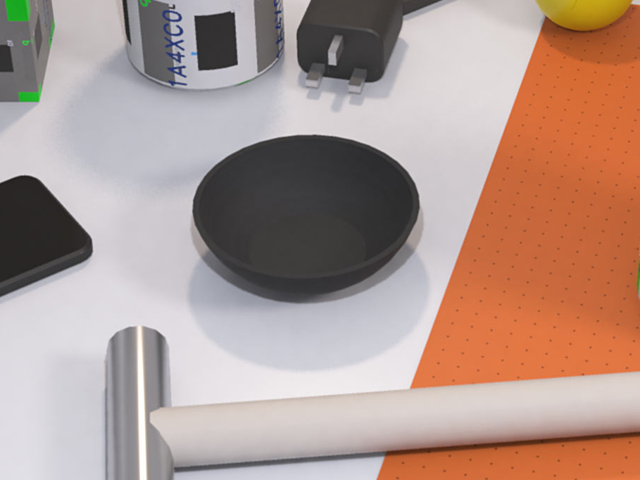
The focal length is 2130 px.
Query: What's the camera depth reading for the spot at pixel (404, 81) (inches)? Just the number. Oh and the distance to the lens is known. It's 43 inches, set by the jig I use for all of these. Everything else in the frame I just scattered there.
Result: 43
